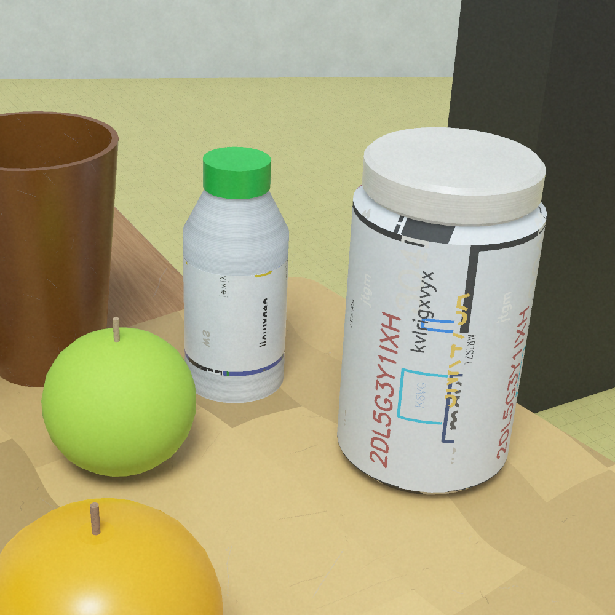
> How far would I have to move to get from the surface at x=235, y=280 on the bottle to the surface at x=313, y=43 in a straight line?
~288.7 centimetres
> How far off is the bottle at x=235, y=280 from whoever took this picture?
~46.9 centimetres
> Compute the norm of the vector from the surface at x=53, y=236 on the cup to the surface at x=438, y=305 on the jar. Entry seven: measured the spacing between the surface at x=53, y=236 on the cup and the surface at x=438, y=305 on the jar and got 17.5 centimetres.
17.5 centimetres
